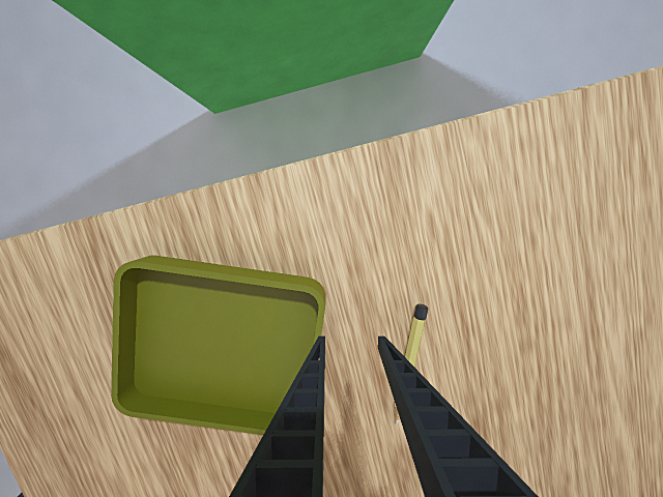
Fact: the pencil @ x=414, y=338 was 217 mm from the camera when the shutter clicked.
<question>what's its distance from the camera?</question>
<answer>The camera is separated from the pencil @ x=414, y=338 by 217 mm.</answer>
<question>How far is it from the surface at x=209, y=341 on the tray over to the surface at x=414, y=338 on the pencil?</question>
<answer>In the real scene, the surface at x=209, y=341 on the tray and the surface at x=414, y=338 on the pencil are separated by 153 mm, point to point.</answer>
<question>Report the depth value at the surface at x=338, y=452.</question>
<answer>In camera coordinates, the surface at x=338, y=452 has a depth of 244 mm.</answer>
